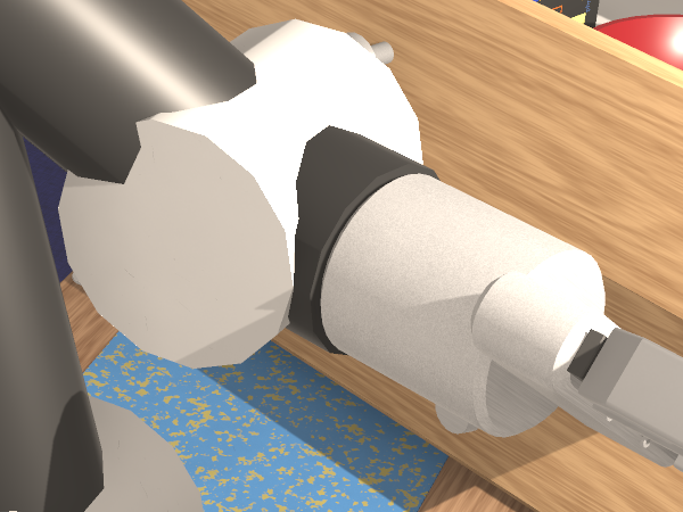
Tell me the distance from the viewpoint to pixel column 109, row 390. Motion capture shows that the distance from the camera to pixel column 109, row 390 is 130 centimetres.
130 centimetres
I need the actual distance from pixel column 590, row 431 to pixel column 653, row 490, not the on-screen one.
4.5 centimetres
